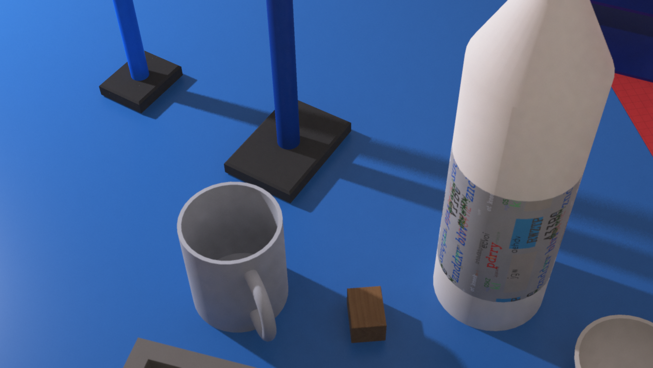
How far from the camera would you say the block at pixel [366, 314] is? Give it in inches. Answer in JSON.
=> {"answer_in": 25.2}
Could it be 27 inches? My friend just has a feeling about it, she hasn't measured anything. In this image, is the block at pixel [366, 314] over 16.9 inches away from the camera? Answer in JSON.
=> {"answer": true}
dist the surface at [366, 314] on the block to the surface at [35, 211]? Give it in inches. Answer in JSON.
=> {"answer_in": 12.1}
